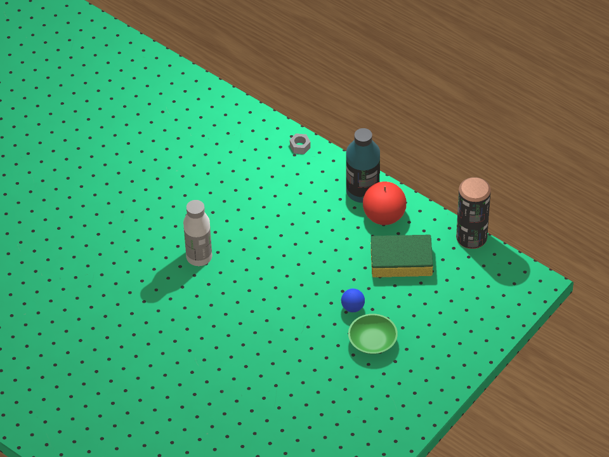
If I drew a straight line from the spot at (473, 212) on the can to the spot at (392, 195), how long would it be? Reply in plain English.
The spot at (473, 212) on the can and the spot at (392, 195) are 15 cm apart.
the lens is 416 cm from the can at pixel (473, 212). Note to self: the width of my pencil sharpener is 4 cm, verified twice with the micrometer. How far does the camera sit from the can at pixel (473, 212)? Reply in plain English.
The depth of the can at pixel (473, 212) is 416 cm.
